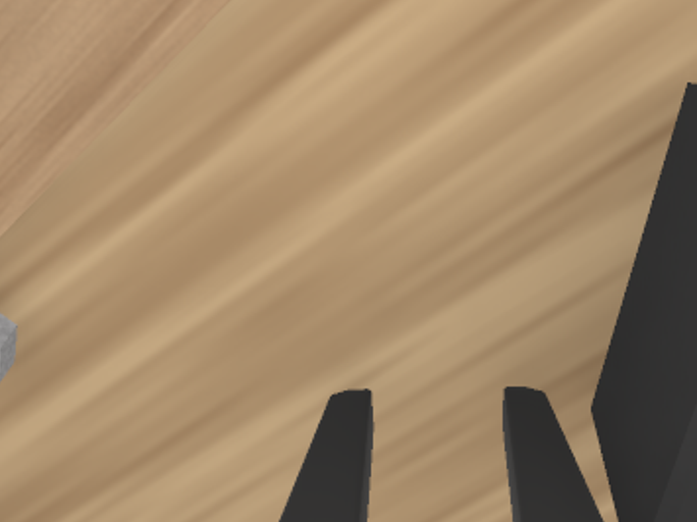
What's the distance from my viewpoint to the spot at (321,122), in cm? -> Roughly 9.6 cm from the viewpoint.
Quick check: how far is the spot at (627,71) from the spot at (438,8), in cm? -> About 2.1 cm.
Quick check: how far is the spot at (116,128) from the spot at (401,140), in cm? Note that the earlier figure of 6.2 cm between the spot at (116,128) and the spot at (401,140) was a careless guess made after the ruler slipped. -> Around 3.1 cm, point to point.
